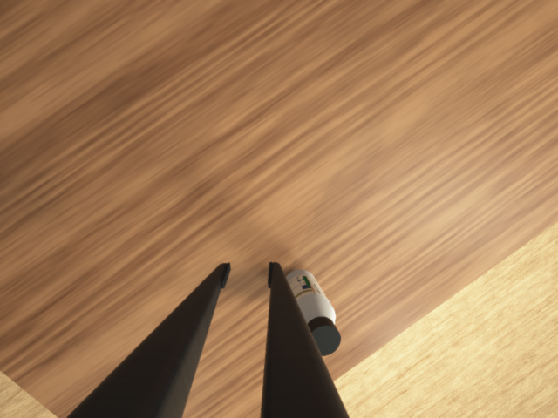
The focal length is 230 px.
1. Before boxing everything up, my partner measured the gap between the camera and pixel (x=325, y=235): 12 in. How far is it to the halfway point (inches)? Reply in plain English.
It works out to 6 in.
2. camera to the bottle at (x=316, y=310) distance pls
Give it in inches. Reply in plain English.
The bottle at (x=316, y=310) sits 8.9 in from the camera.
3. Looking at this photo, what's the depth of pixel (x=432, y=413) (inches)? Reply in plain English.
The scene depth at pixel (x=432, y=413) is 56.4 in.
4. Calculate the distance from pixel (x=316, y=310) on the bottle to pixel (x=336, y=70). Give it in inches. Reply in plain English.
From pixel (x=316, y=310) on the bottle to pixel (x=336, y=70) it is 10.5 in.
